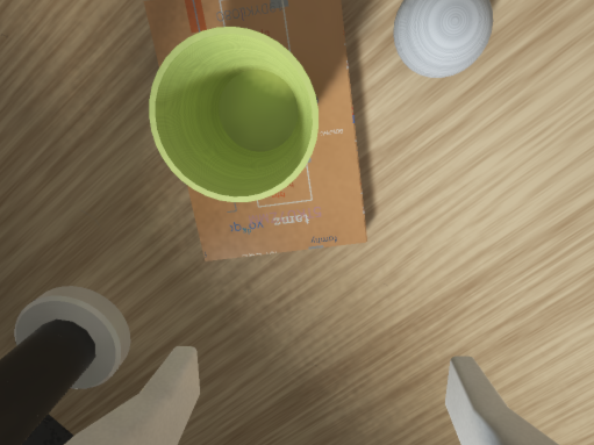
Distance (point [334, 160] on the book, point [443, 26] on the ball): 10 cm
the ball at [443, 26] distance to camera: 22 cm
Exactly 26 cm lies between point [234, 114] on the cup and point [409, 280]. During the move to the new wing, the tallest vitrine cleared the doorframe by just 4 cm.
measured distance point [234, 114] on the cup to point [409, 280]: 26 cm
